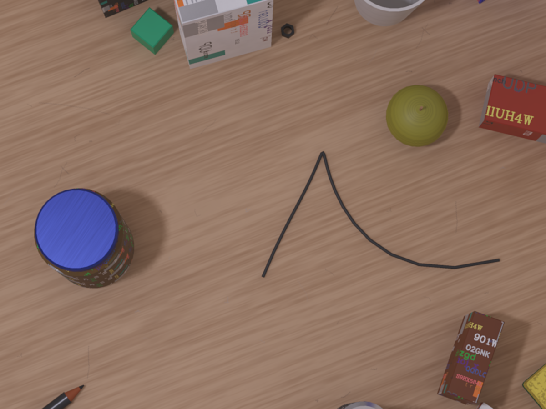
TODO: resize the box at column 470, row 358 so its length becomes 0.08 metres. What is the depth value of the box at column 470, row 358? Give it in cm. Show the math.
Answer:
True size ≈ 8.7 cm
Edges: (456, 401), (485, 315)
Apparent size = sqrt((485 - 456)^2 + (401 - 315)^2) = 91 px
Focal length ≈ 1410 px
Depth = focal length * true size / apparent size = 1410 * 8.7 / 91 = 134.8 cm
